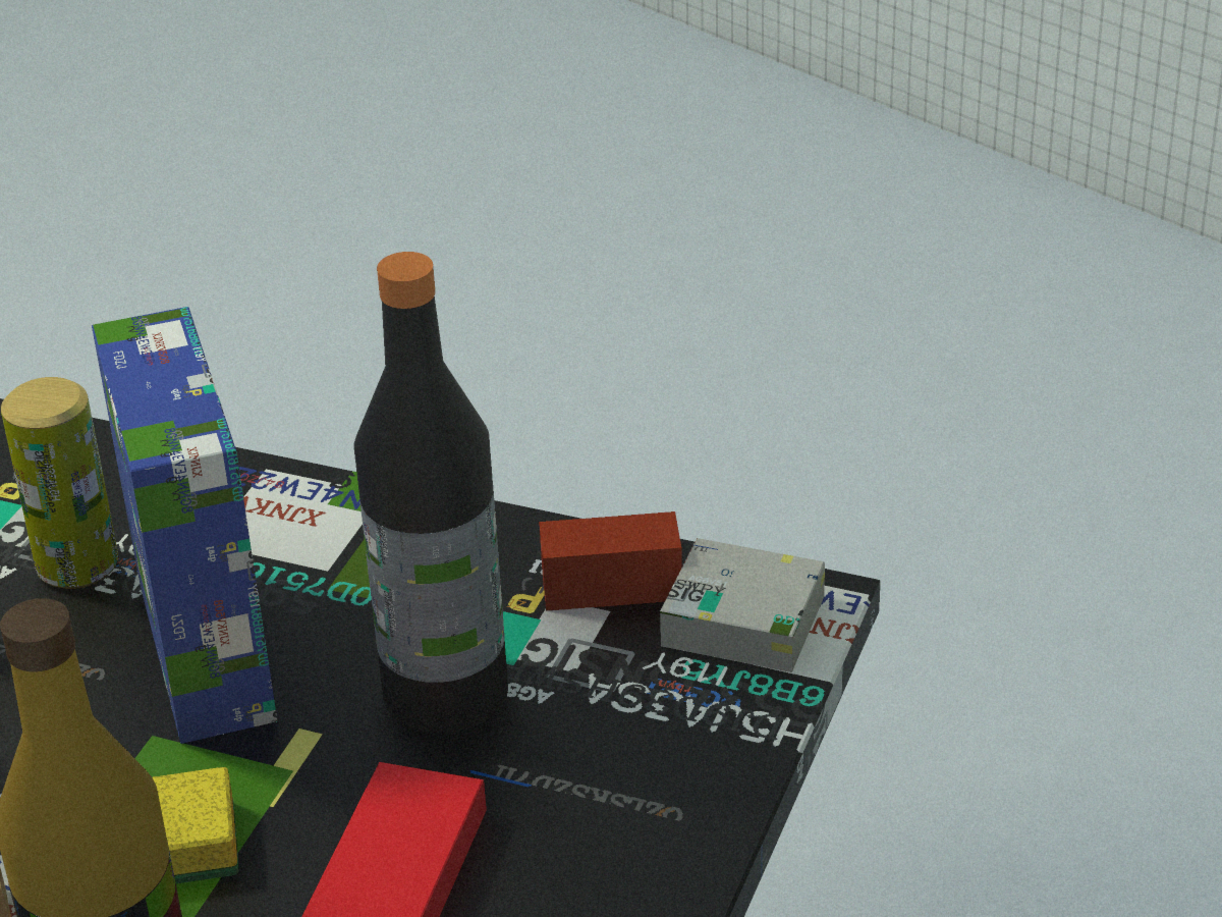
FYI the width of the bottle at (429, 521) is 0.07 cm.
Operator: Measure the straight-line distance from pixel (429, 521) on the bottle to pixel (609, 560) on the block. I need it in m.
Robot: That's roughly 0.19 metres.
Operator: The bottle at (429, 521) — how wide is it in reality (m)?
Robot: I think there's been a mix-up: it looks like 0.07 metres, not 0.07 cm.
